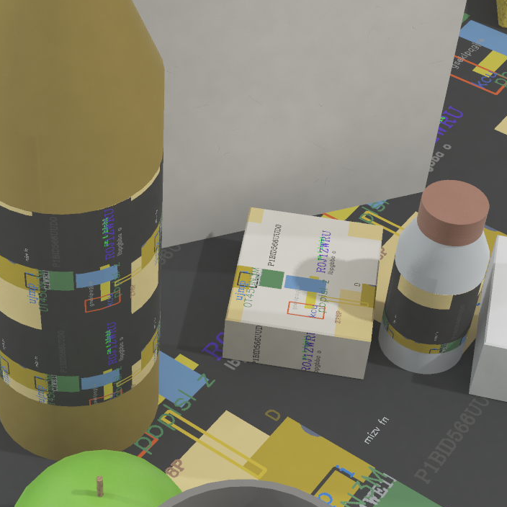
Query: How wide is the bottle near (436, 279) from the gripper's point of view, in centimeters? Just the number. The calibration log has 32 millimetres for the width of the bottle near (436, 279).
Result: 3.2
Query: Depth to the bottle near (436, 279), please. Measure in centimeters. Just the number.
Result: 42.8
